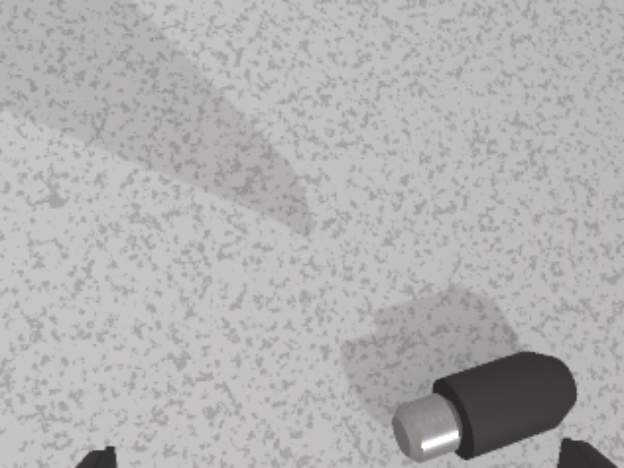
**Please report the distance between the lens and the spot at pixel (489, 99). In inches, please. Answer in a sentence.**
The spot at pixel (489, 99) has a depth from the camera of 8.3 inches.

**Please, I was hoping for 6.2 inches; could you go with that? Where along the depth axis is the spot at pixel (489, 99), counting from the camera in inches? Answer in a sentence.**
The distance from the camera to the spot at pixel (489, 99) is 8.3 inches.

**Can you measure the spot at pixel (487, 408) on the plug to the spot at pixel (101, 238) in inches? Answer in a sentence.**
A straight line from the spot at pixel (487, 408) on the plug to the spot at pixel (101, 238) would be 4 inches long.

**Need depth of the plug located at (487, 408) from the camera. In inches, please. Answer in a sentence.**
The plug located at (487, 408) has a depth from the camera of 6.7 inches.

